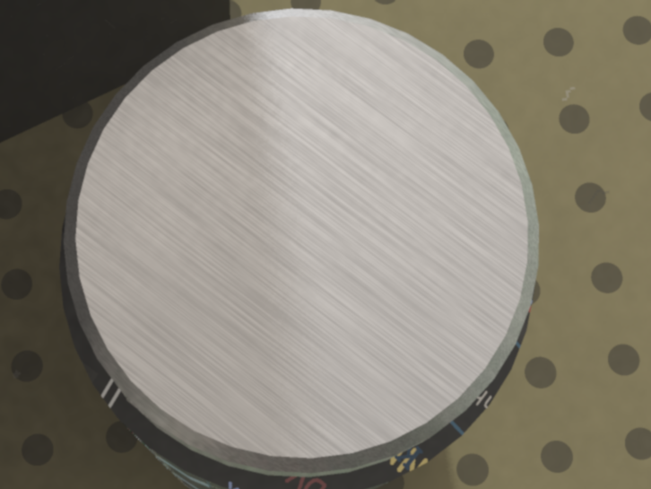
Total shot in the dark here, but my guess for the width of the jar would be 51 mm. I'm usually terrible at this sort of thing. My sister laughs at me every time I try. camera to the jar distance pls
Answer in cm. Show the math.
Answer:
Actual span ~ 7.4 cm
Opposite edges: (83, 362), (517, 145)
Span in pixels = sqrt((517 - 83)**2 + (362 - 145)**2) = 485 px
Focal length ~ 1400 px
Distance = focal length * actual span / span in pixels = 1400 * 7.4 / 485 = 21.4 cm
